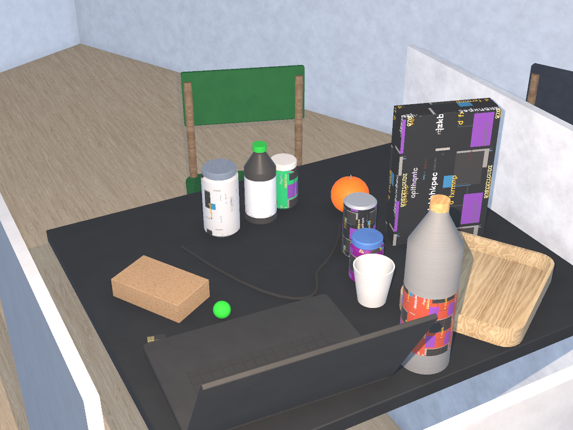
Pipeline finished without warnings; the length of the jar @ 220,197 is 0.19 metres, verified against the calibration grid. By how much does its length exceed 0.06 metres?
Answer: It works out to 0.13 metres.
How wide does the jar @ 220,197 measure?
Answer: 0.09 metres
